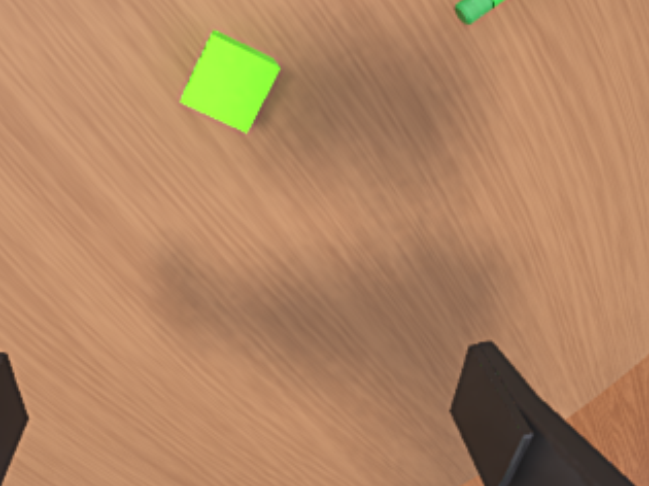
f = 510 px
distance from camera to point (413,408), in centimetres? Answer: The depth of point (413,408) is 25.4 cm.
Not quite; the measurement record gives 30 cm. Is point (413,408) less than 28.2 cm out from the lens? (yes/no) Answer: No.
